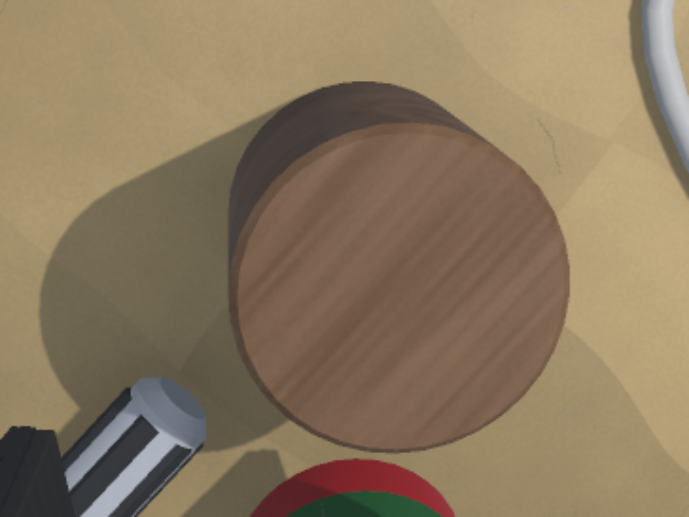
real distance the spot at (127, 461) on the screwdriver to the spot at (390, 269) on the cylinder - 7 cm
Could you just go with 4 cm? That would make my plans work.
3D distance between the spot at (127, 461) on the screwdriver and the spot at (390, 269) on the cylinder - 7 cm
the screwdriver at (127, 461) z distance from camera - 21 cm
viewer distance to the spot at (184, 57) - 21 cm
